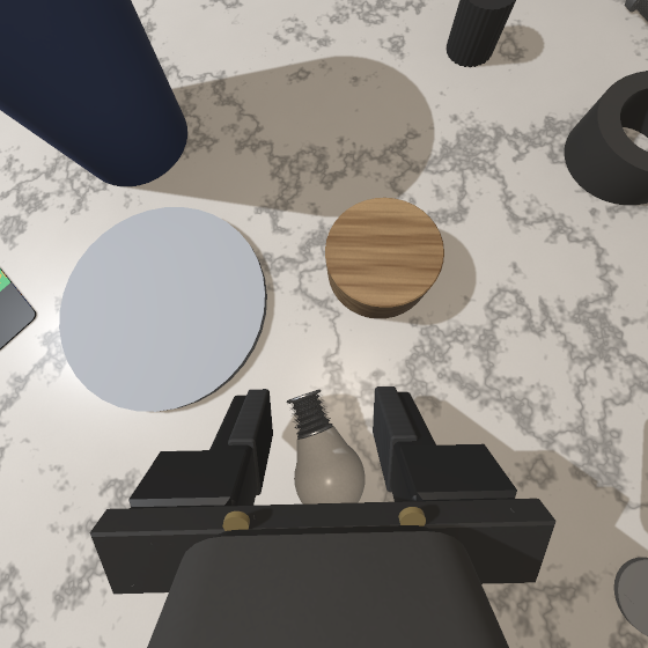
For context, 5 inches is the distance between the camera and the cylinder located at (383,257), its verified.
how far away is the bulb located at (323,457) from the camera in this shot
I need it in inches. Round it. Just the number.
4

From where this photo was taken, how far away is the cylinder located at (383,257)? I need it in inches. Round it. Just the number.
5

